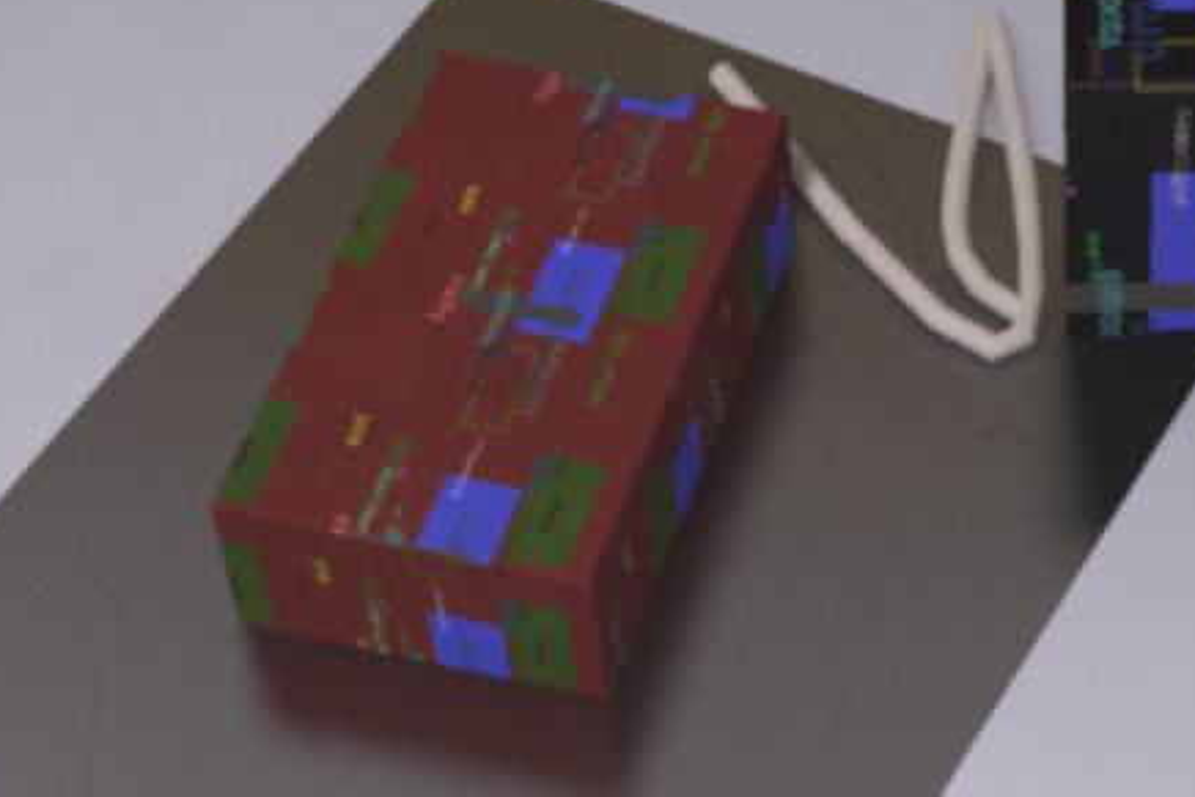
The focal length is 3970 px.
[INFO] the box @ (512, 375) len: 145 mm
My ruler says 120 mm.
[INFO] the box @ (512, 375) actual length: 120 mm
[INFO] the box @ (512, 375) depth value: 714 mm
